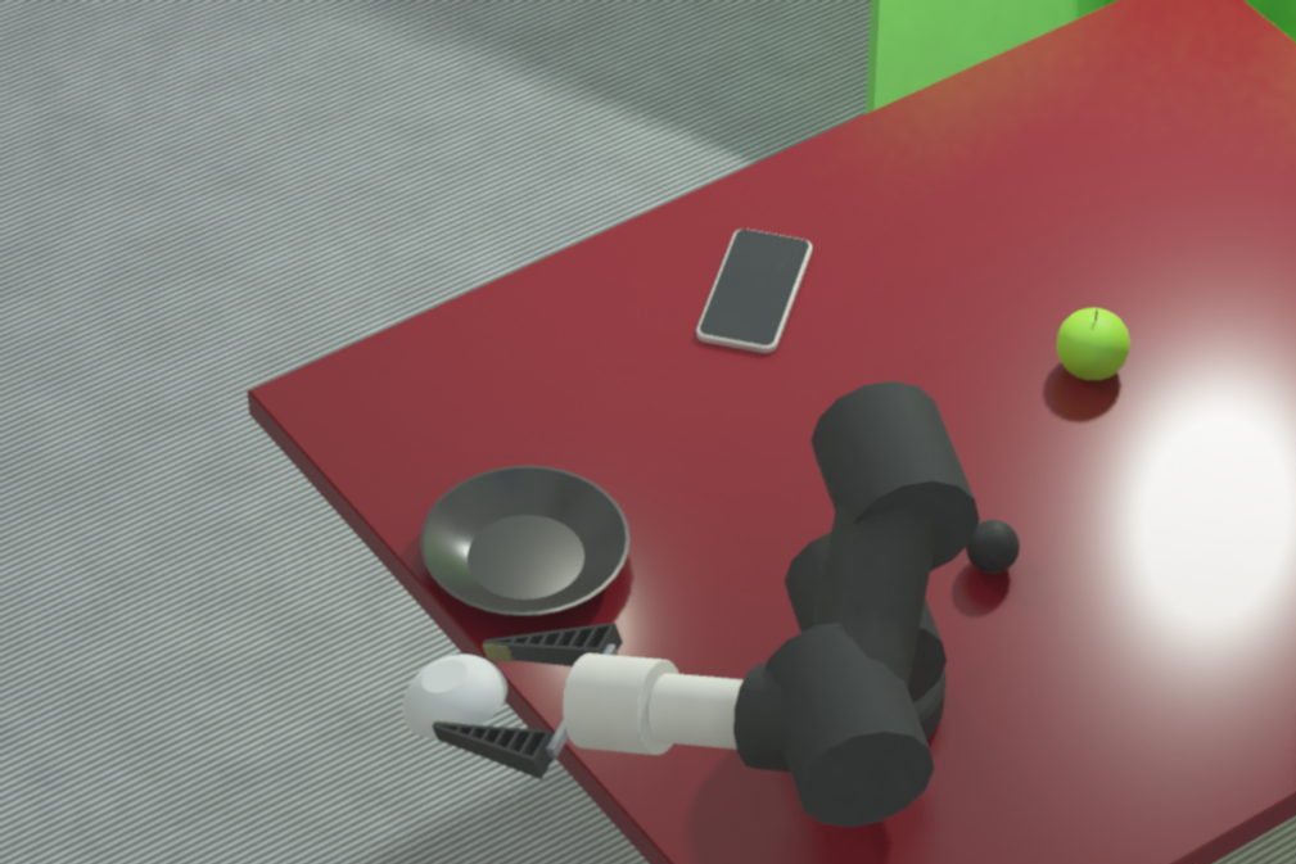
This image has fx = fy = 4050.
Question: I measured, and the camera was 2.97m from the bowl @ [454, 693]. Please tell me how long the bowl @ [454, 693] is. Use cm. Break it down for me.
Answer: Depth = 297.0 cm (given)
Edges: (402, 708), (504, 679)
Size in pixels = √((504 − 402)² + (708 − 679)²) = 106 px
Actual size = depth × size in pixels / focal length = 297.0 × 106 / 4050 = 7.8 cm
